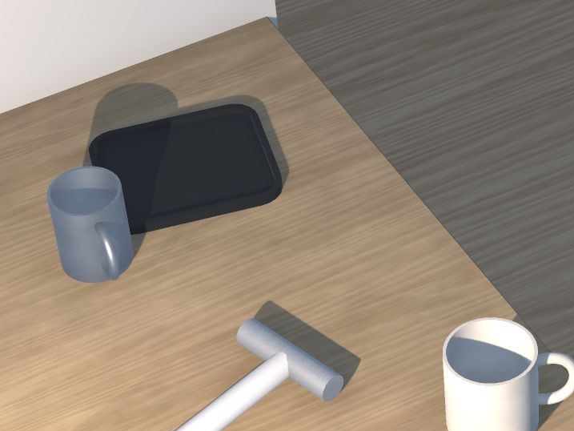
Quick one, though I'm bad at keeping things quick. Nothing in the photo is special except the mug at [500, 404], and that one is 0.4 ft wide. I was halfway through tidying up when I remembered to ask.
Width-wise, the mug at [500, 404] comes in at 0.4 ft.
